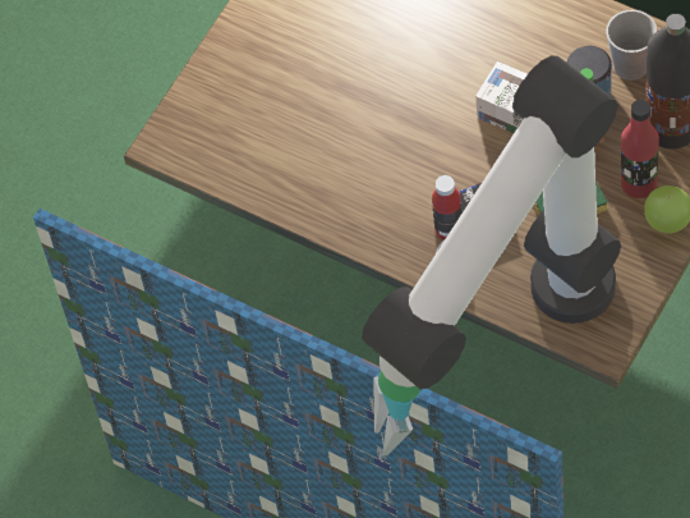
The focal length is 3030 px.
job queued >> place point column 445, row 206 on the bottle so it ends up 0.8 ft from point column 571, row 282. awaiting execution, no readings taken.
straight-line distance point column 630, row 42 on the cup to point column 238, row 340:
2.8 ft
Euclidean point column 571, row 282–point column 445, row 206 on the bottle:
0.9 ft
